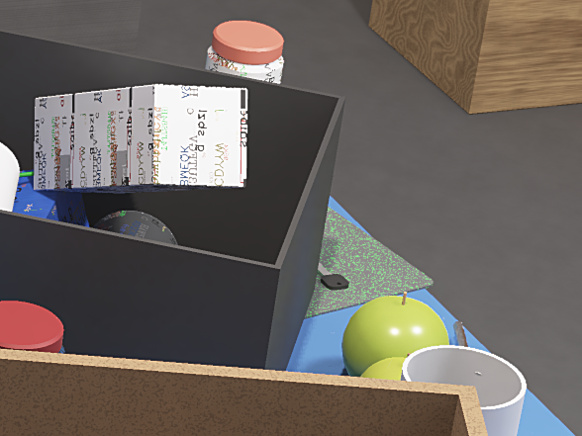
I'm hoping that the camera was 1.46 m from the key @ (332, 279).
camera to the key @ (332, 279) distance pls 2.56 m.
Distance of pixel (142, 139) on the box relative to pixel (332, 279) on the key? 0.33 m.
